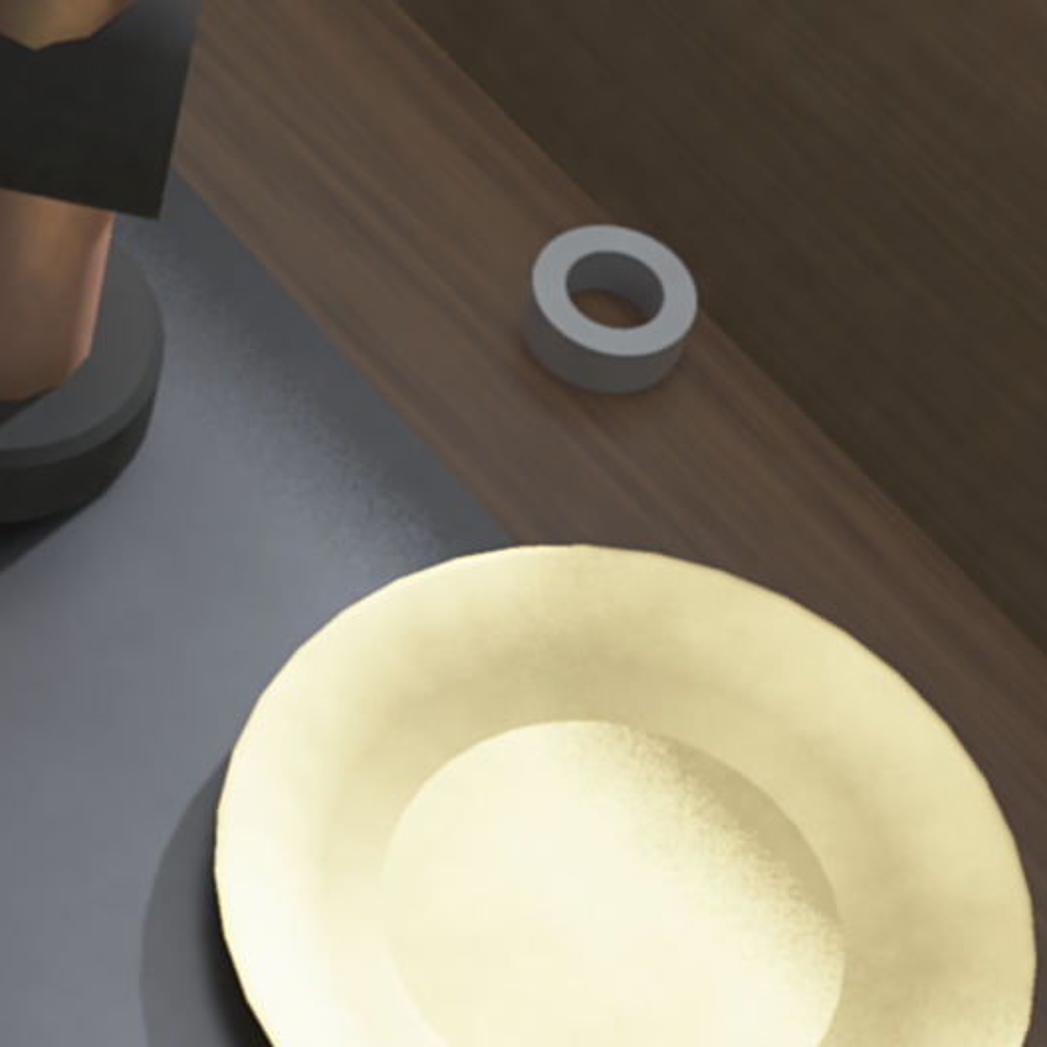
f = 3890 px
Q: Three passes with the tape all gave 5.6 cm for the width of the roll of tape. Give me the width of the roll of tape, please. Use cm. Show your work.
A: Actual size = 5.6 cm (your figure)
There's nothing to calculate: the width is 5.6 cm.
